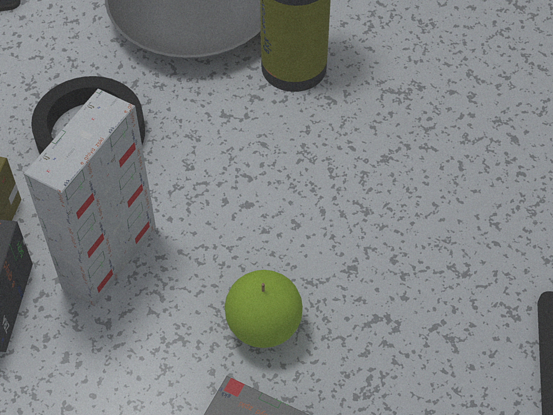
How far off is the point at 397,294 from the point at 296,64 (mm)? My estimate is 249 mm.
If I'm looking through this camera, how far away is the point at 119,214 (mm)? Approximately 887 mm.
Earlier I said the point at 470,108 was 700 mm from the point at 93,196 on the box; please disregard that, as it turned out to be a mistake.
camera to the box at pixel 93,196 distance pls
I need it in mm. Depth: 830 mm.
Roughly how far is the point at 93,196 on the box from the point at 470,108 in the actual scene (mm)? My estimate is 406 mm.
